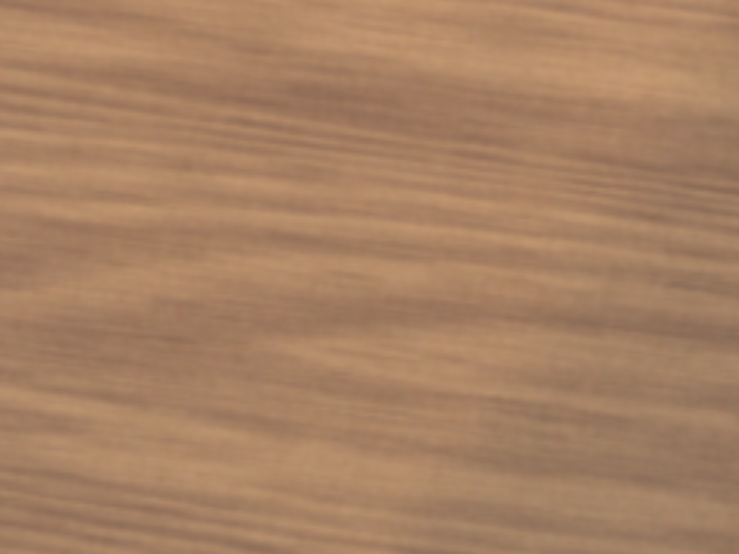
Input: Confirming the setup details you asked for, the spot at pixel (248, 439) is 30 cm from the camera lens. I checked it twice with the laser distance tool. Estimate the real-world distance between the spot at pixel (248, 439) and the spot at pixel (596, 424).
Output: Approximately 6.6 cm
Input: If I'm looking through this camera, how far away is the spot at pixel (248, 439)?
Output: 30 cm
